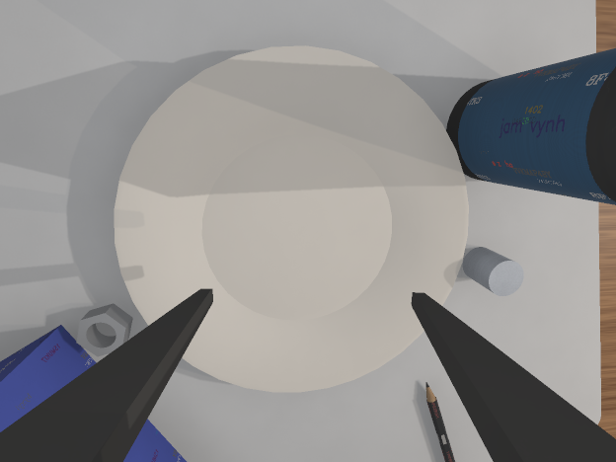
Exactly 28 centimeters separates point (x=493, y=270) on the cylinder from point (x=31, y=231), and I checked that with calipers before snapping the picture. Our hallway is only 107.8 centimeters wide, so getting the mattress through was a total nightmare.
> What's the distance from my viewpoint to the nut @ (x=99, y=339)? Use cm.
23.1
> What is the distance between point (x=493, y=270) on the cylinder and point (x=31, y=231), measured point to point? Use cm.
28
